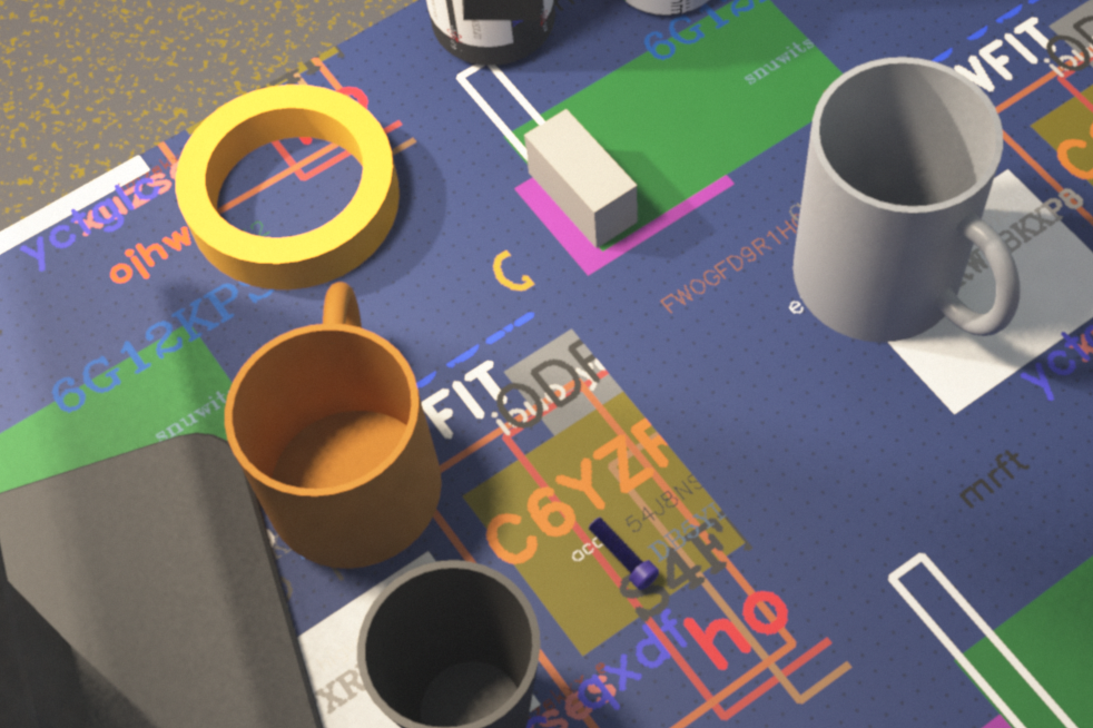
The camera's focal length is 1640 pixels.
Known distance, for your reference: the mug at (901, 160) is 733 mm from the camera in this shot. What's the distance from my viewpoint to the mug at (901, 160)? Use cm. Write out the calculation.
Distance = 73.3 cm (as stated)
Answer: 73.3 cm
